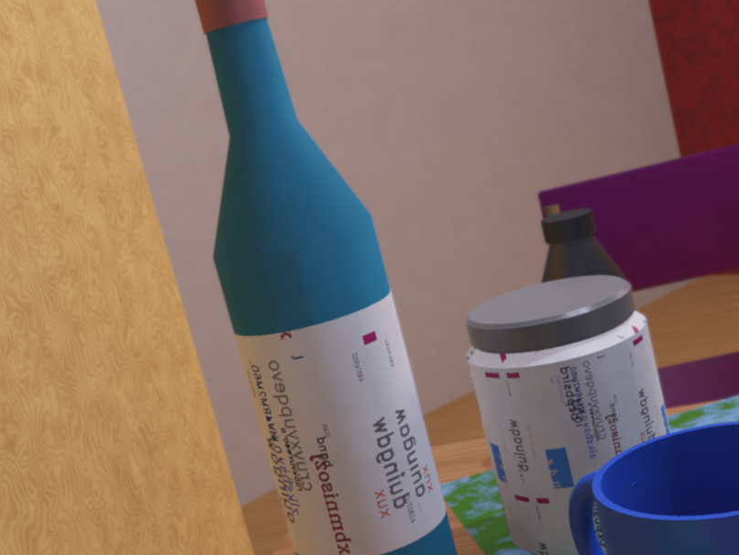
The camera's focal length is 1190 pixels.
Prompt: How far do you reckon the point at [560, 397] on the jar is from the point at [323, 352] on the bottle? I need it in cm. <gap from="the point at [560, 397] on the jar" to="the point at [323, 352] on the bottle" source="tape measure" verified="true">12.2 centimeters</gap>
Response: 12.2

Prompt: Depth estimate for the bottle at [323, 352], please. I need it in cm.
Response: 56.3

